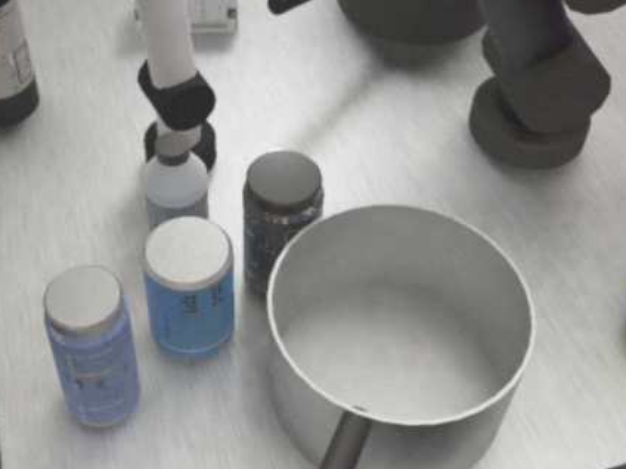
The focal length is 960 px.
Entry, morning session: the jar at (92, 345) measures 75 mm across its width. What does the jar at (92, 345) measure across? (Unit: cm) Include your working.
Real span = 7.5 cm (given)
Answer: 7.5 cm
